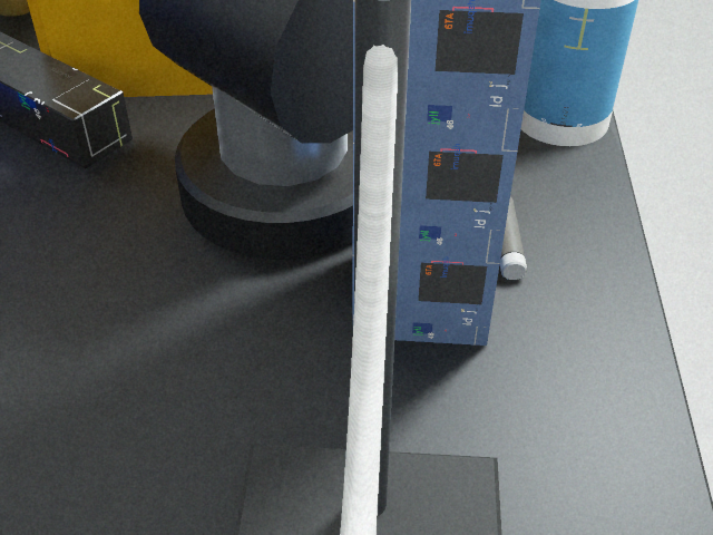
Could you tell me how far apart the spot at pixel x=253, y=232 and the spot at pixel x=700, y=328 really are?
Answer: 1.212 m
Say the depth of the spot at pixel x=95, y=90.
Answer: 0.565 m
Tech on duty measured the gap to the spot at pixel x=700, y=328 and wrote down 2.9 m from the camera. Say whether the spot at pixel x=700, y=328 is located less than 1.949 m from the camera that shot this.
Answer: no
